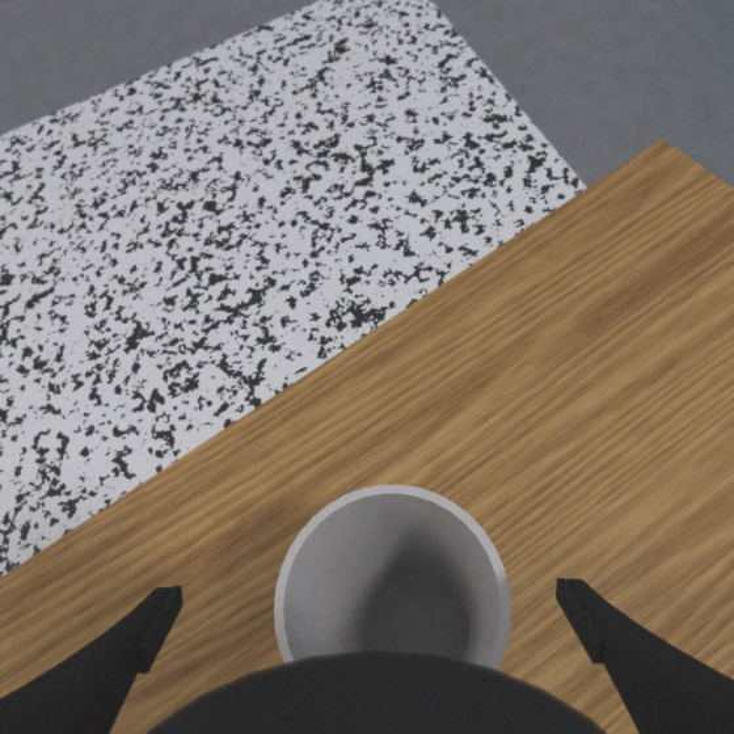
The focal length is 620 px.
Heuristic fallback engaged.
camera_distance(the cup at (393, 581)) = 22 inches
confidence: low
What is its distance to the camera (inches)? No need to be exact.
Roughly 11 inches.
